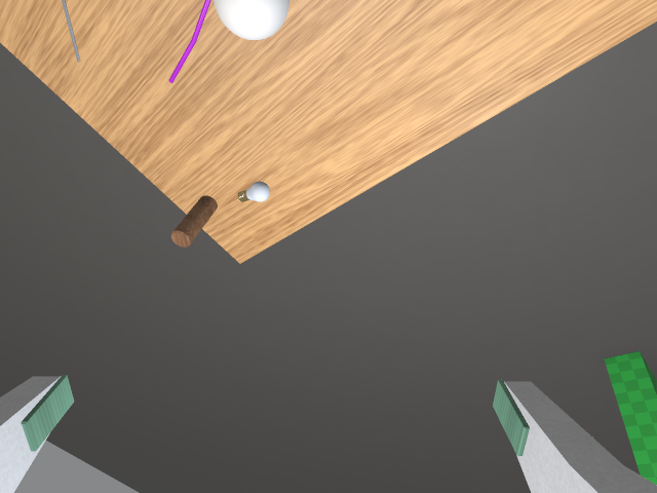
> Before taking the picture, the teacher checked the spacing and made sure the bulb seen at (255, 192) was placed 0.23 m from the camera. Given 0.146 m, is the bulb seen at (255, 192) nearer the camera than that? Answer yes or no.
No
